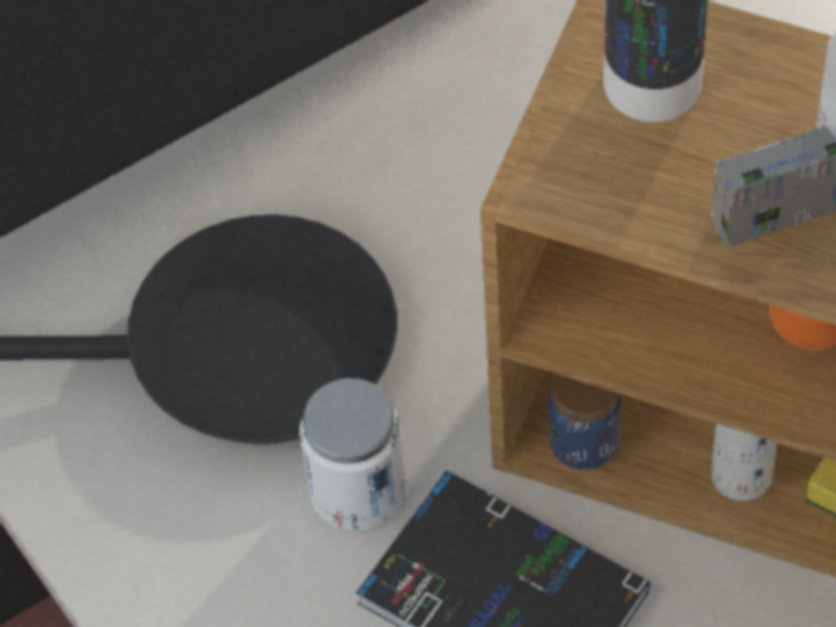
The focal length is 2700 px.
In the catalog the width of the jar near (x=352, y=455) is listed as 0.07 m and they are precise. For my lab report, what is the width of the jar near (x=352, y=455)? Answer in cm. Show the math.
Real span ≈ 7.0 cm (as stated)
No estimate is needed, so the answer is 7.0 cm.
